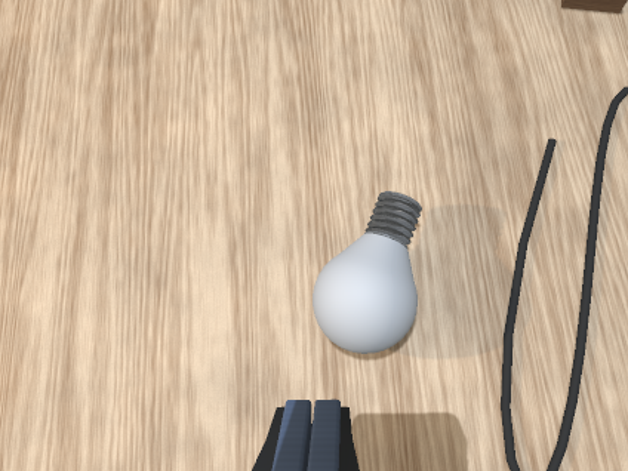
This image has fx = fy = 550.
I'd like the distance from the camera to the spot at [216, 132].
Its depth is about 35.5 cm.

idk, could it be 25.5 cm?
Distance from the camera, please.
35.5 cm from the camera.

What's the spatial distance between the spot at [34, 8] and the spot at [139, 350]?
That's roughly 26.5 cm.

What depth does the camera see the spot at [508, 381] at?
Close to 29.1 cm.

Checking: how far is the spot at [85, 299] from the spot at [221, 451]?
Looks like 12 cm.

